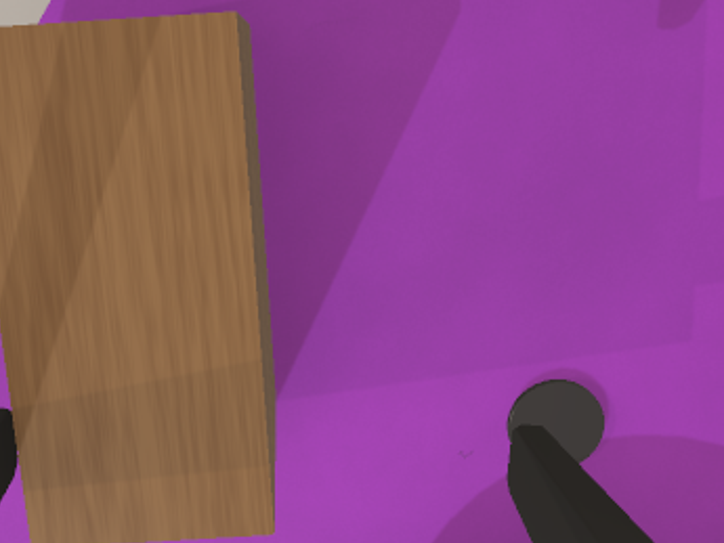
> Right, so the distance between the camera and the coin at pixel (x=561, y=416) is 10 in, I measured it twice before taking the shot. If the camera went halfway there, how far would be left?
5 in
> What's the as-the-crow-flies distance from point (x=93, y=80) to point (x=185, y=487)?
4 in
